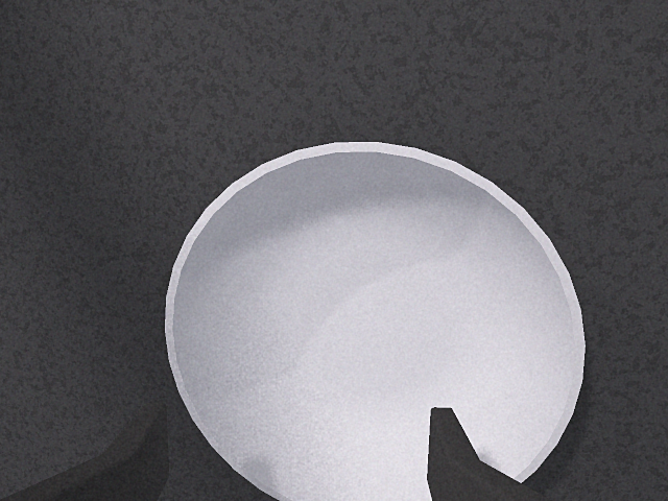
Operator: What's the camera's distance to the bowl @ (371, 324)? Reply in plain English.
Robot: The depth of the bowl @ (371, 324) is 0.229 meters.
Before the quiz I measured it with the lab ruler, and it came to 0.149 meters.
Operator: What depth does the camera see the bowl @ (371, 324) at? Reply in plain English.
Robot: The camera sees the bowl @ (371, 324) at a depth of 0.149 meters.
